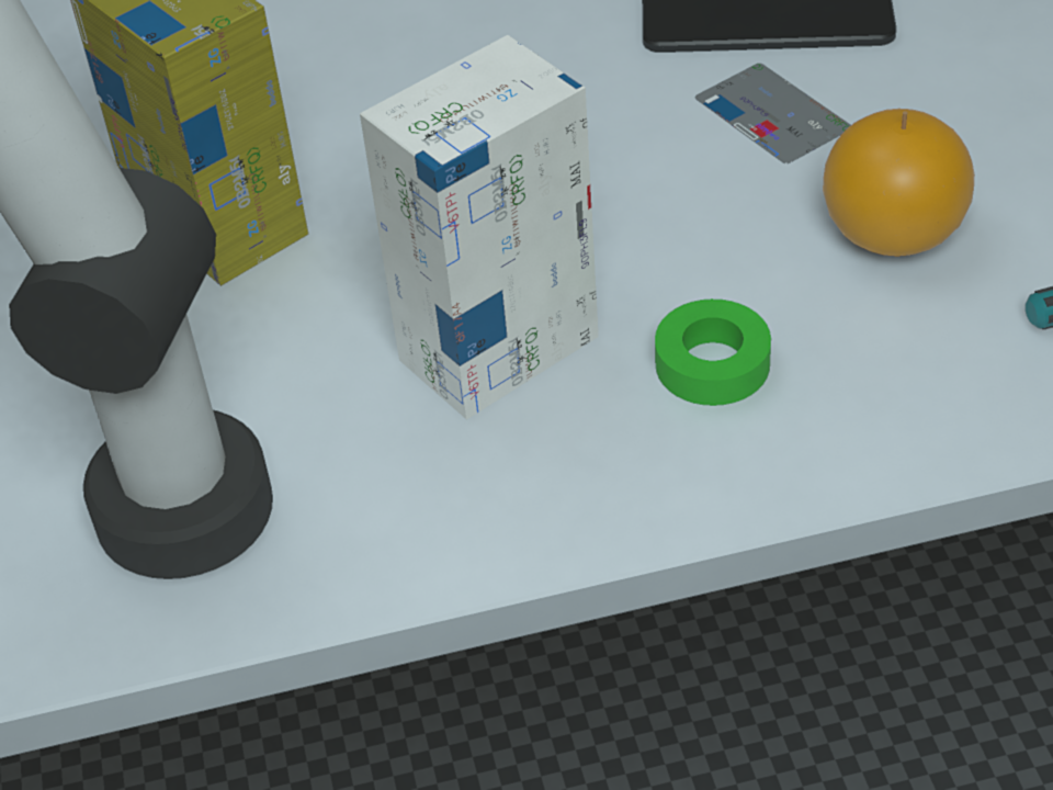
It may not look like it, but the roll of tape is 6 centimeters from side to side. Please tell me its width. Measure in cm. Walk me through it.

True span ≈ 6.0 cm (your figure)
No estimate is needed, so the answer is 6.0 cm.
